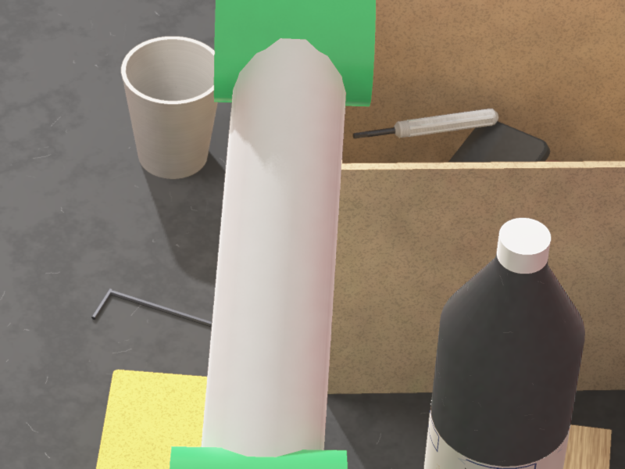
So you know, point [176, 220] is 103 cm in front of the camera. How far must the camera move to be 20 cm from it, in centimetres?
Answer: 83 cm.
